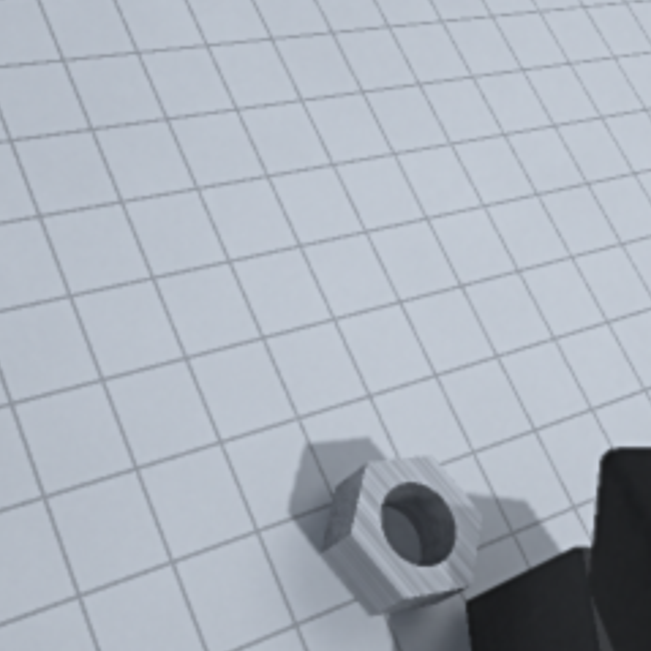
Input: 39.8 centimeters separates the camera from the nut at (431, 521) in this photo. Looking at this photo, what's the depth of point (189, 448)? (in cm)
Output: Approx. 38.3 centimeters.
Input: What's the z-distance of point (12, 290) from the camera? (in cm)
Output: Approx. 38 centimeters.
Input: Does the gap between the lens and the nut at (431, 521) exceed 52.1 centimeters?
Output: No.
